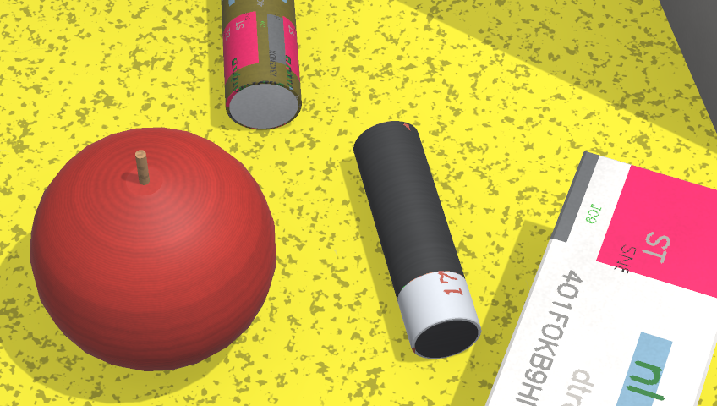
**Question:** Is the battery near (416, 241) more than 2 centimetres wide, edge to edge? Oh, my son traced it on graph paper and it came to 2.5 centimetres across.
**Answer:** yes

